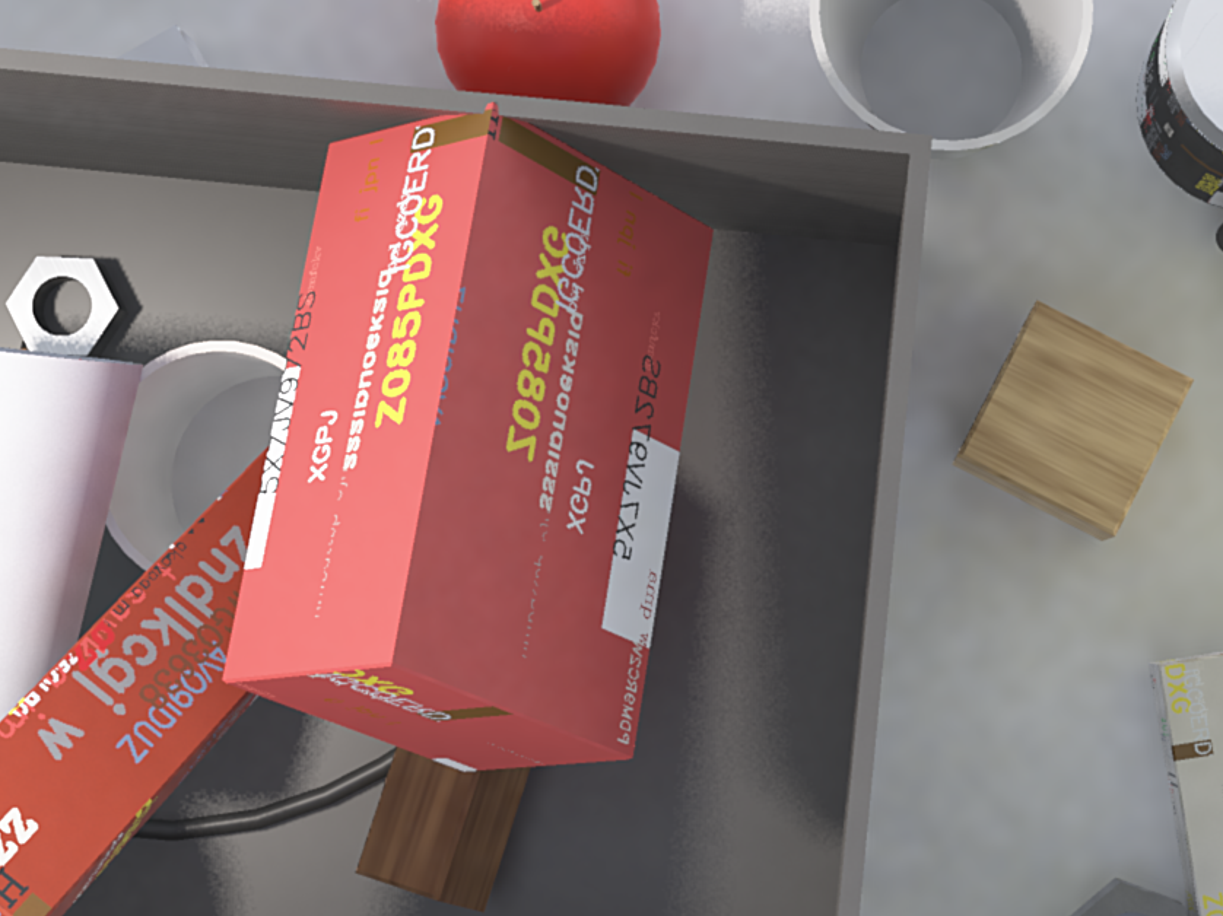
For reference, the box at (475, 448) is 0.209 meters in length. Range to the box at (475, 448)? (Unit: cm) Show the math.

Actual size = 20.9 cm (given)
Endpoints: (420, 754), (544, 132)
Size in pixels = √((544 − 420)² + (754 − 132)²) = 634 px
Focal length ≈ 3280 px
Distance = focal length × actual size ÷ size in pixels = 3280 × 20.9 ÷ 634 = 108.1 cm
